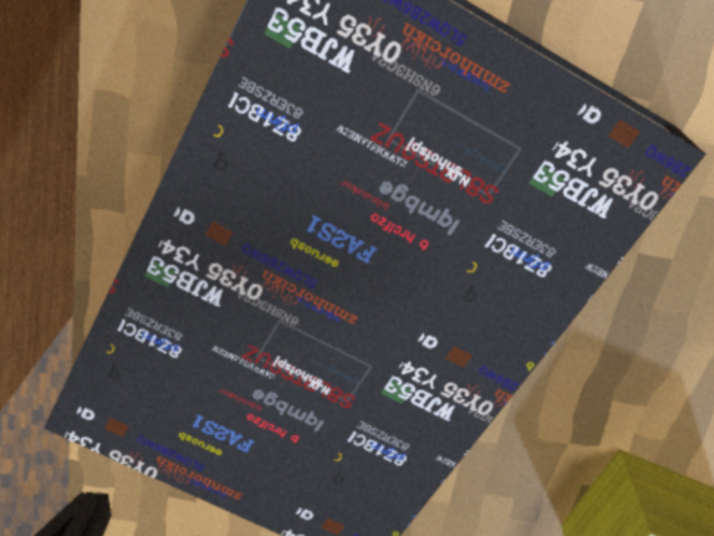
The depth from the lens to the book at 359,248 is 0.232 m.
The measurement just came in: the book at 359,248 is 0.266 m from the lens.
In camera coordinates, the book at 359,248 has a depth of 0.266 m.
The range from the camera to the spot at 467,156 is 0.25 m.
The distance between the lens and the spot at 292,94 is 0.244 m.
